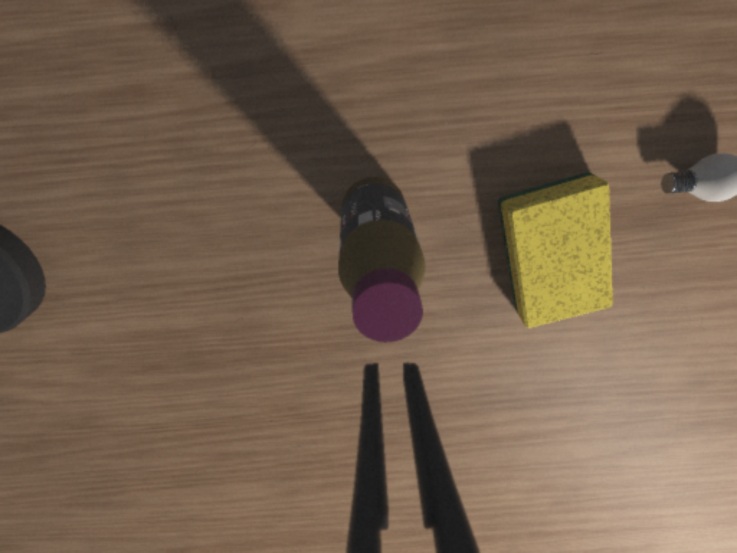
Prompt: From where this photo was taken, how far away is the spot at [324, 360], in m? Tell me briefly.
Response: The spot at [324, 360] sits about 0.36 m away.

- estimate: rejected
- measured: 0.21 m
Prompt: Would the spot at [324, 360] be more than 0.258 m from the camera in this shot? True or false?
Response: False.

